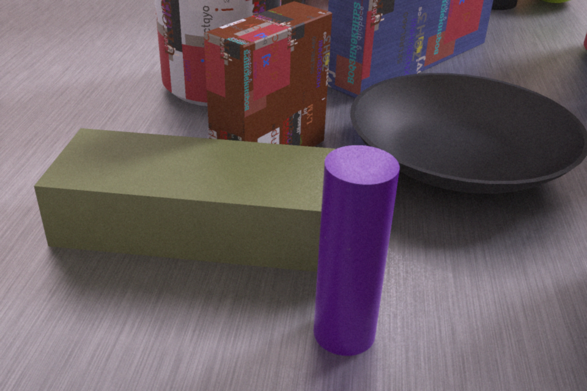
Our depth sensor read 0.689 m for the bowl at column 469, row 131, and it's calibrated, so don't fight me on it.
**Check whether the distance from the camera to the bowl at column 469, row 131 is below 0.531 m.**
Nope

